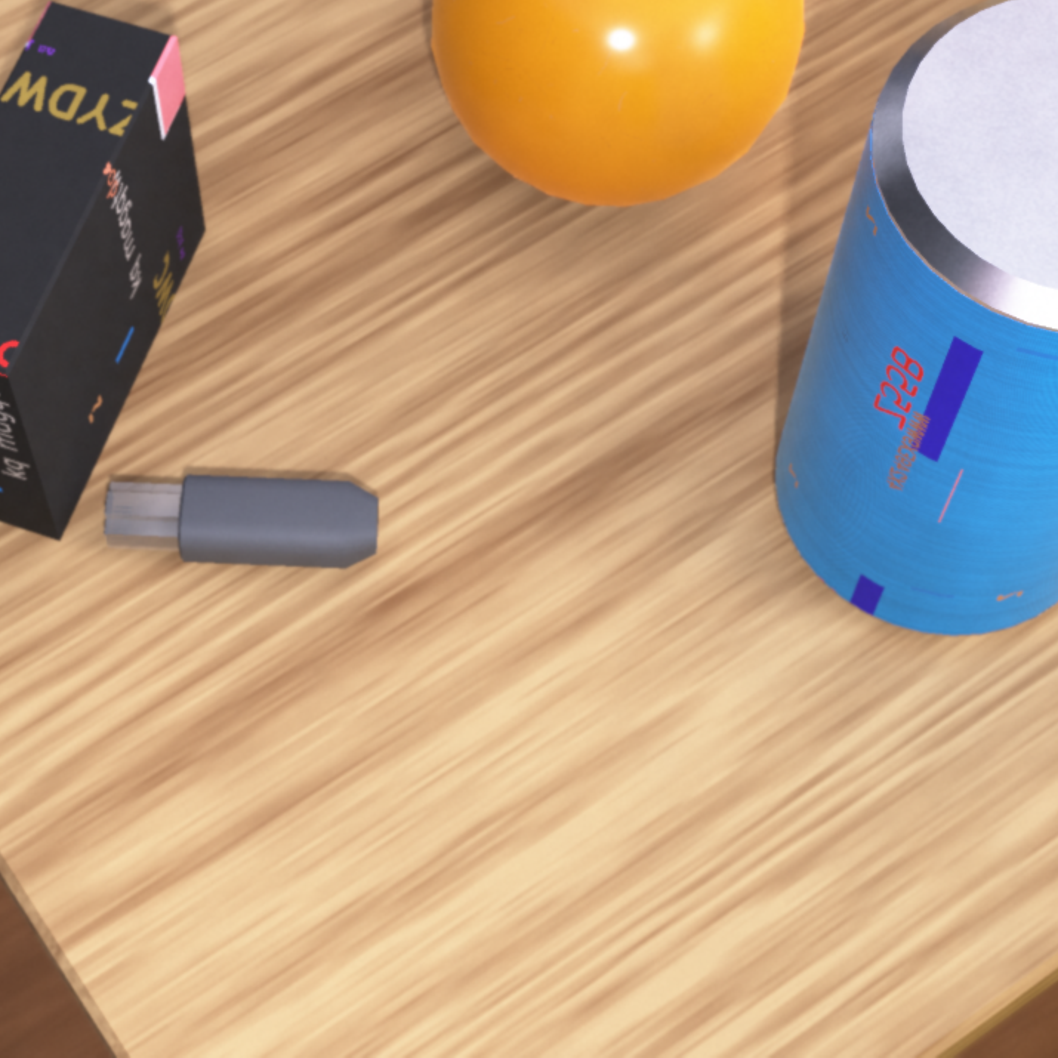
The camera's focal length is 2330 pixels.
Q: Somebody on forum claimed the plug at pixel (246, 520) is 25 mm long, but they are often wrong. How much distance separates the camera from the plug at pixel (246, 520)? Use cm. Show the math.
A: Actual size ≈ 5.4 cm
Endpoints: (105, 515), (377, 526)
Size in pixels = sqrt((377 - 105)^2 + (526 - 515)^2) = 272 px
Depth = focal length * actual size / size in pixels = 2330 * 5.4 / 272 = 46.3 cm
